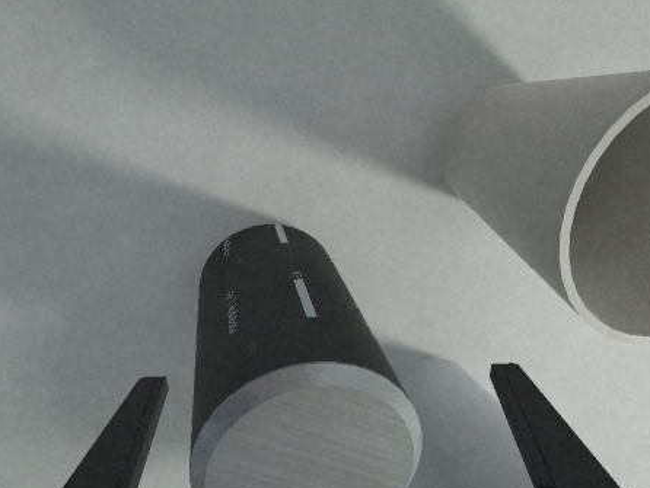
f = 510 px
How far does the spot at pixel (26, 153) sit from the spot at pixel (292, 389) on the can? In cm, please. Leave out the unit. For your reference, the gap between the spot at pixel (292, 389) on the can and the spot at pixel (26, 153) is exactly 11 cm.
11
